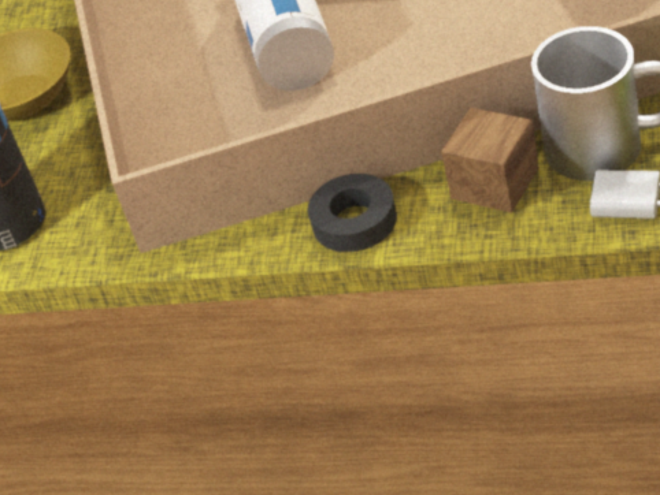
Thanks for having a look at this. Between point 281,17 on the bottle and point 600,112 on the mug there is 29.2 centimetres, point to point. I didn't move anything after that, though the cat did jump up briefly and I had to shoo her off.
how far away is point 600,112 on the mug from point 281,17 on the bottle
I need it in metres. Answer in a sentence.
A string stretched from point 281,17 on the bottle to point 600,112 on the mug would measure 0.292 m.
